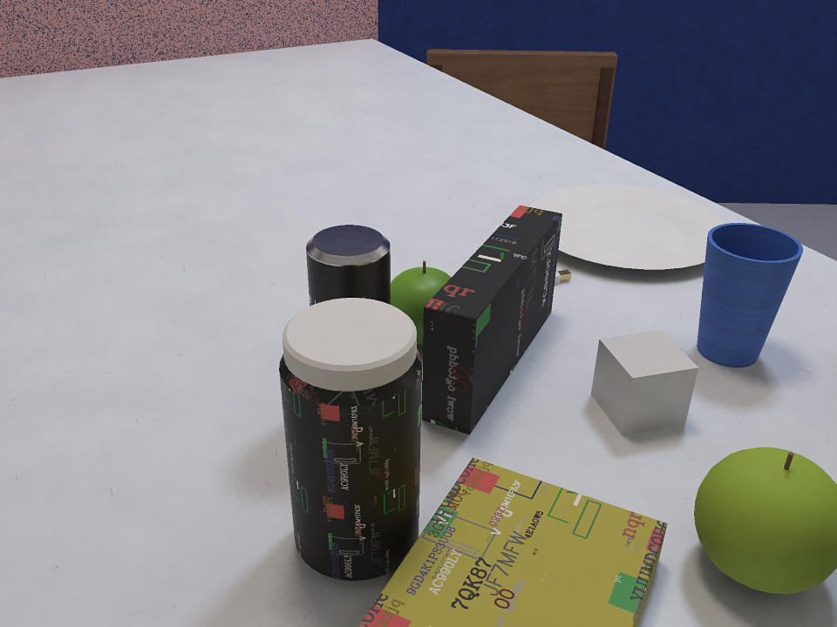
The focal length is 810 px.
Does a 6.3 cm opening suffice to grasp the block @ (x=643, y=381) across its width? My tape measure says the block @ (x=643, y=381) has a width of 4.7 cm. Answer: yes
